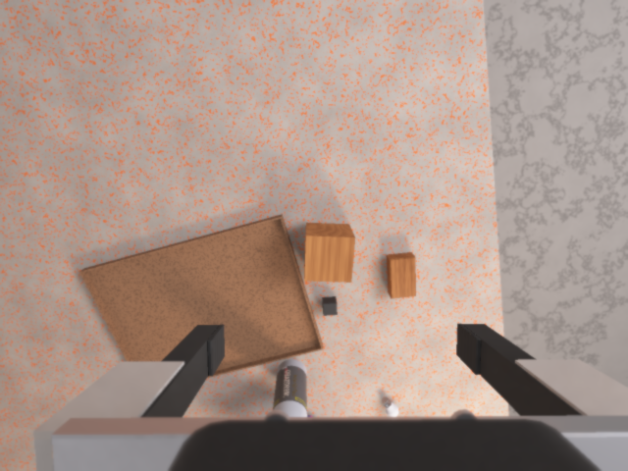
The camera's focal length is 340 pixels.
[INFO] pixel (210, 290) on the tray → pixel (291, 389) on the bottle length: 7 inches
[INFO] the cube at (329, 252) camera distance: 16.4 inches
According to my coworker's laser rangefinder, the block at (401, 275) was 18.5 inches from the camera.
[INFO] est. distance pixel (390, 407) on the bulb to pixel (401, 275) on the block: 9.1 inches
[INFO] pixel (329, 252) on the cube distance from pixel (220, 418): 13.8 inches
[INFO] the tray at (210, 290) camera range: 19.3 inches
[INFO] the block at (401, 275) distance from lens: 18.5 inches
